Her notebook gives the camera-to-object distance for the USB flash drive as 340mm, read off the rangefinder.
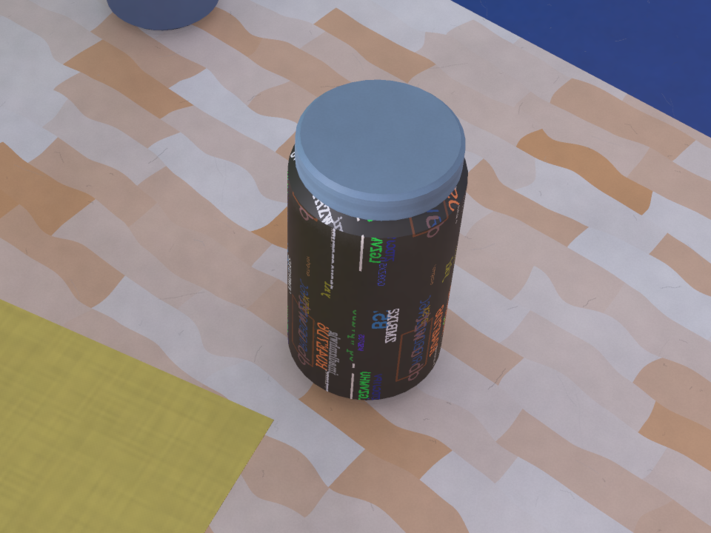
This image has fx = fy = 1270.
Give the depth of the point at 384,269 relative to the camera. About 511mm.
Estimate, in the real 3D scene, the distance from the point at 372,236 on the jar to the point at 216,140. About 223mm.
